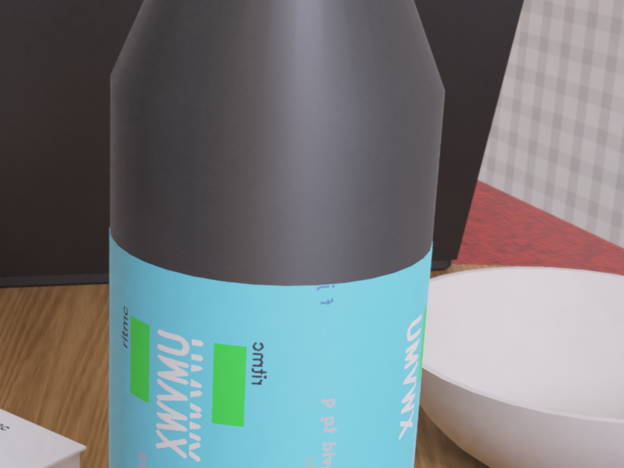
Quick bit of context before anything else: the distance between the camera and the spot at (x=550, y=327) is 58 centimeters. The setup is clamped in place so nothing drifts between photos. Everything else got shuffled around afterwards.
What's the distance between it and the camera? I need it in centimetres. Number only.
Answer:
58
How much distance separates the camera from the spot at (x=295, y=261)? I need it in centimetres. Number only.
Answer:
26.1
